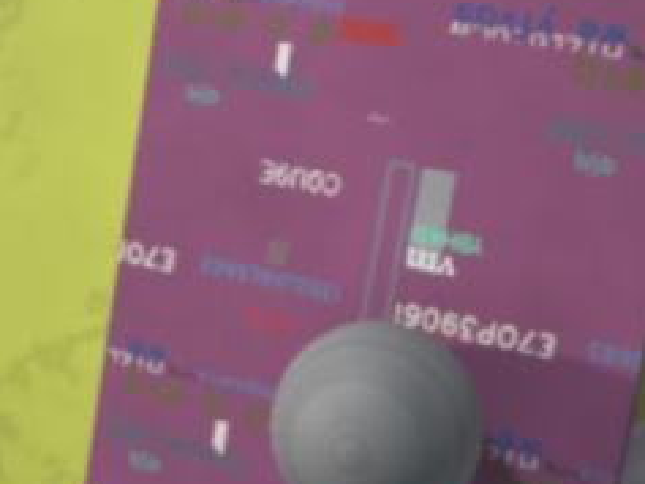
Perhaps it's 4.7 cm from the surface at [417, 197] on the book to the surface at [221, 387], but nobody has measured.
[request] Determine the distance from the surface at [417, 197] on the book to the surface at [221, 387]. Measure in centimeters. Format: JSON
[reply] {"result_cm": 6.4}
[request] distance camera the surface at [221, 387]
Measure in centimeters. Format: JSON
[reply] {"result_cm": 25}
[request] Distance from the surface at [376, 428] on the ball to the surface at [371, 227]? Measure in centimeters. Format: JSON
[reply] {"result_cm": 5.5}
